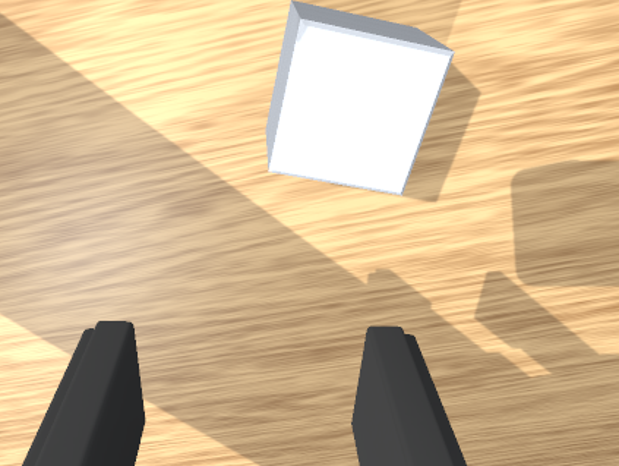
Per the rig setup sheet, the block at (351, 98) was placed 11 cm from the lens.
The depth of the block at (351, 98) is 11 cm.
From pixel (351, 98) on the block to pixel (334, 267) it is 6.7 cm.
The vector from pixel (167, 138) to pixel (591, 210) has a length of 12.4 cm.
